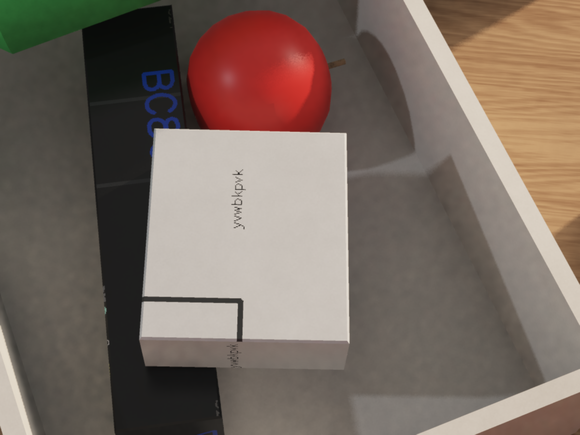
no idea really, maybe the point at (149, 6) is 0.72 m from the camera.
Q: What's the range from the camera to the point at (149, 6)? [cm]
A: 54.3
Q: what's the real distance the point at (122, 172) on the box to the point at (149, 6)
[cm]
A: 11.8
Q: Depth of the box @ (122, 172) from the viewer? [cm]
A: 45.7
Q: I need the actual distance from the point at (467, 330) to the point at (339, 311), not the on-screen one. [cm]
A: 9.3
